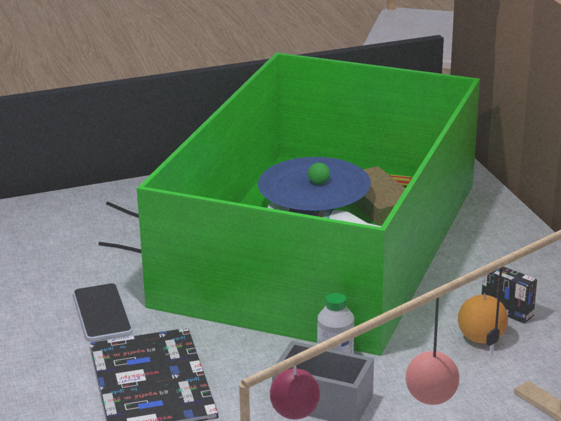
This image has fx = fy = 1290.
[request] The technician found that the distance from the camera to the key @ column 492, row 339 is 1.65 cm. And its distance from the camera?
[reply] About 1.65 m, going by the photo. Is 1.65 cm a typo?
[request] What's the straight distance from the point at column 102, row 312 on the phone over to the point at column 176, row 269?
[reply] 0.15 m
